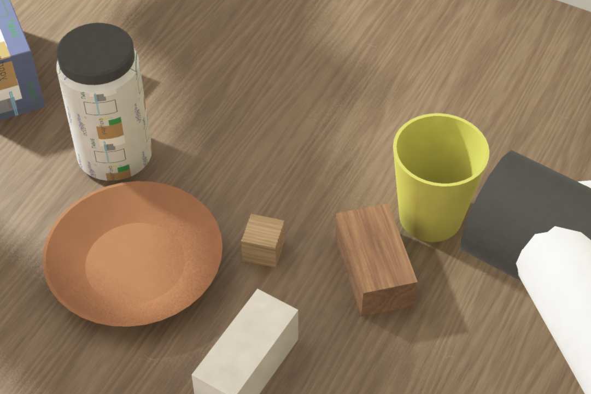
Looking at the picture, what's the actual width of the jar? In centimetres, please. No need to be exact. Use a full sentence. In reality, the jar is 7 centimeters wide.
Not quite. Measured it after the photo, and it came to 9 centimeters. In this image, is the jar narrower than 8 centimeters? No
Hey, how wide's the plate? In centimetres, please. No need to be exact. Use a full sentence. The width of the plate is 20 centimeters.
